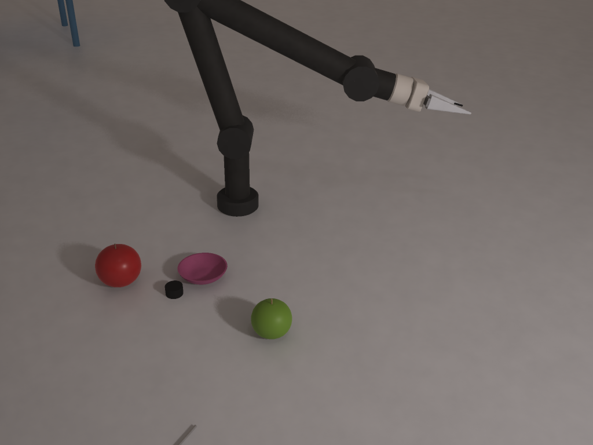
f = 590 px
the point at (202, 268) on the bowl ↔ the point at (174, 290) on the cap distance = 98 millimetres
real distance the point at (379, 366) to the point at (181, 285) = 396 millimetres
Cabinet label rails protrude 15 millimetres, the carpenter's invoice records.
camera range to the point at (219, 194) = 1375 millimetres
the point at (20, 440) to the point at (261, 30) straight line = 819 millimetres
